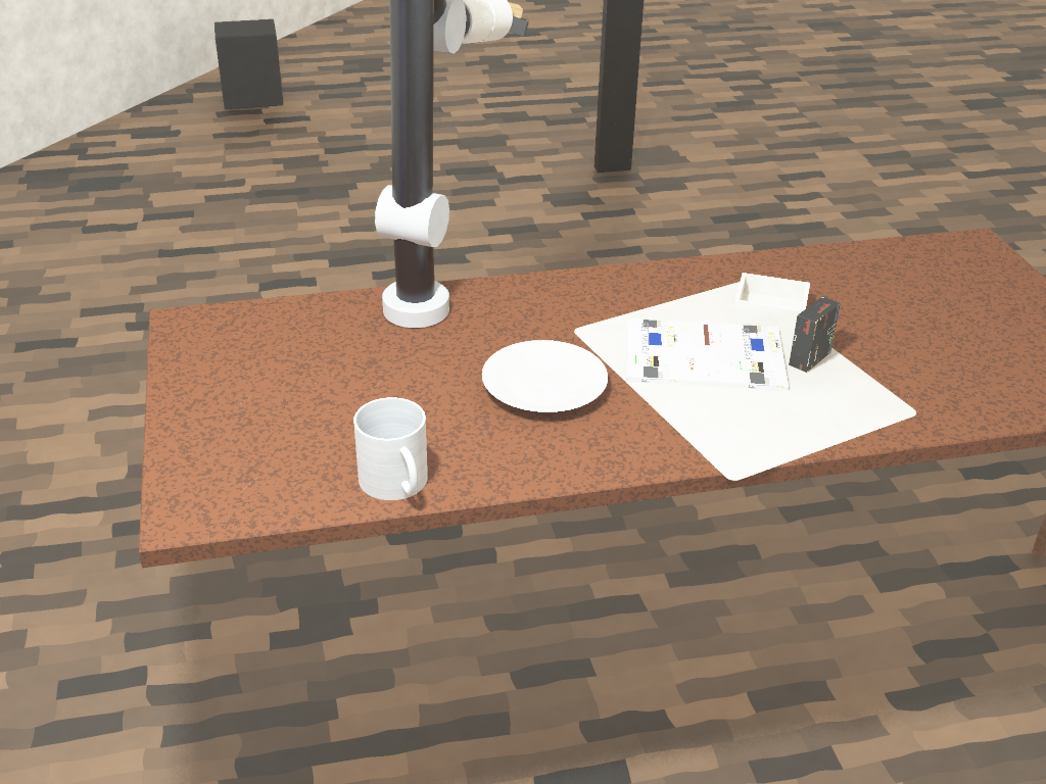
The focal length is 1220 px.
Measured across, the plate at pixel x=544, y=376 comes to 0.18 m.
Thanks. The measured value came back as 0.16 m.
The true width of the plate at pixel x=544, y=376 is 0.16 m.
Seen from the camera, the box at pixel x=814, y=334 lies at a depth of 1.58 m.
